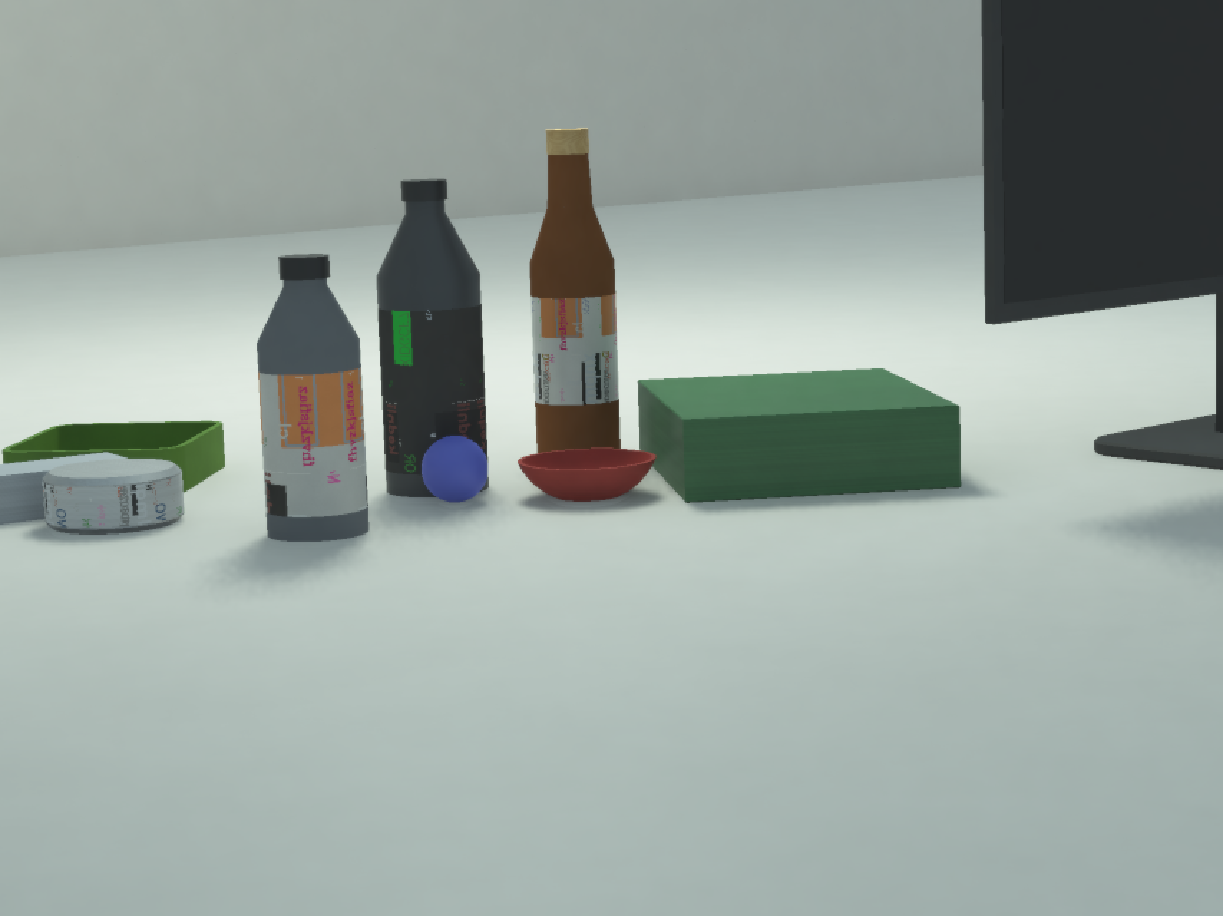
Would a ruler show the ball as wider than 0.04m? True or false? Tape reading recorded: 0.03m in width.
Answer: False.
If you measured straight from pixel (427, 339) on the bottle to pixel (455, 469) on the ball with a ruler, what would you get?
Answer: 0.07m
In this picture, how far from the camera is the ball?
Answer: 1.14m from the camera.
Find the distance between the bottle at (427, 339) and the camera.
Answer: The camera is 1.16m from the bottle at (427, 339).
